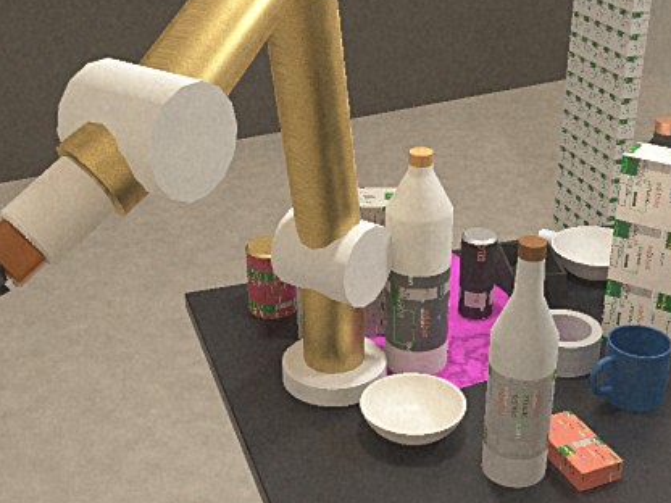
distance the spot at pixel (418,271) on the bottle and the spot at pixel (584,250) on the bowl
49.6 centimeters
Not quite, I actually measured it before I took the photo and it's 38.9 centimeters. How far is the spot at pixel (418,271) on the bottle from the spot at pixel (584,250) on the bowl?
38.9 centimeters
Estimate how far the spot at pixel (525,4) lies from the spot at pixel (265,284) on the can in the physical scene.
332.3 centimeters
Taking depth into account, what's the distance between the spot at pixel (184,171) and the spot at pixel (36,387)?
178.3 centimeters
